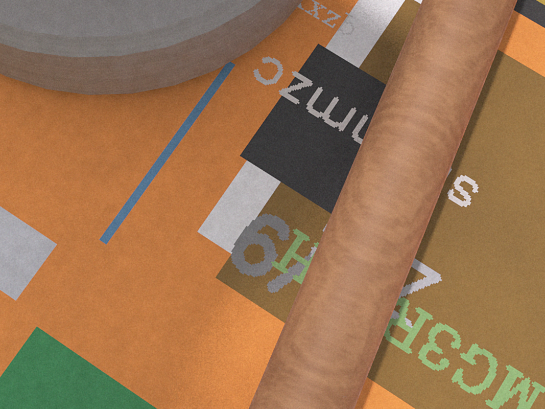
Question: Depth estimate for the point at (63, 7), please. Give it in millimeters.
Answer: 272

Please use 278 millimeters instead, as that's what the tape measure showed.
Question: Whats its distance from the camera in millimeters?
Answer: 278

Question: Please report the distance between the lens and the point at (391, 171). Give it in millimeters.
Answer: 277

